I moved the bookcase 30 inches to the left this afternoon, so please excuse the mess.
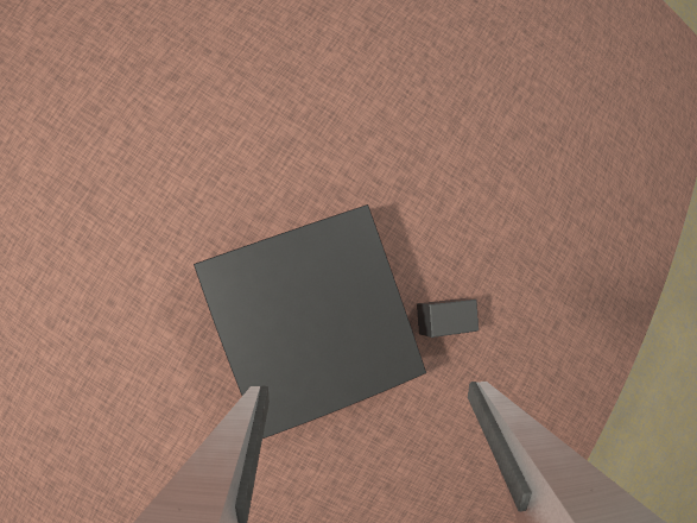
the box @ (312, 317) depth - 12.7 inches
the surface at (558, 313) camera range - 16 inches
